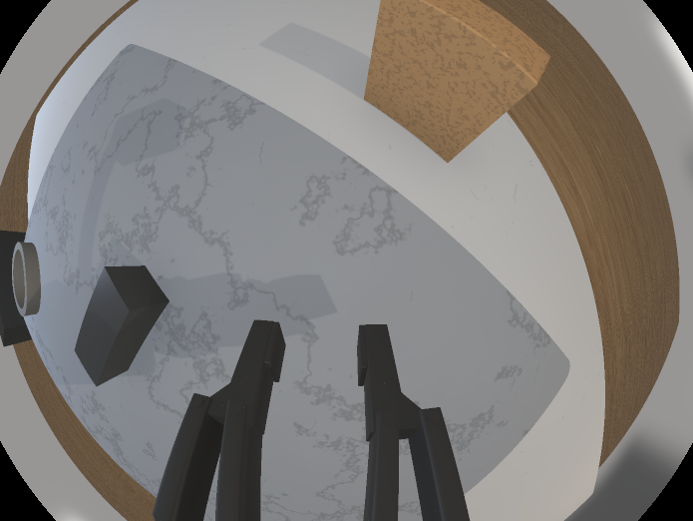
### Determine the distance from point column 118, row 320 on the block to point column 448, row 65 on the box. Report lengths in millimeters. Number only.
205

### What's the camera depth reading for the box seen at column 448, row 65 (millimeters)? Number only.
71

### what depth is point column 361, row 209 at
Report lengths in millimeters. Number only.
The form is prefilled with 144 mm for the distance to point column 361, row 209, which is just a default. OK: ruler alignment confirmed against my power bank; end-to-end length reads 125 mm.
134

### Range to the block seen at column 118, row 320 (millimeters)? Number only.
91

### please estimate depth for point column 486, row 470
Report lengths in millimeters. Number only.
138

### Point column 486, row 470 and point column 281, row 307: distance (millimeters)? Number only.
233

